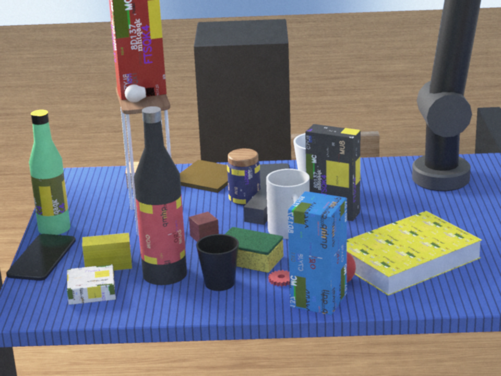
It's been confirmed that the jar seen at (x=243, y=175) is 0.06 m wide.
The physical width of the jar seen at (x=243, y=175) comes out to 0.06 m.
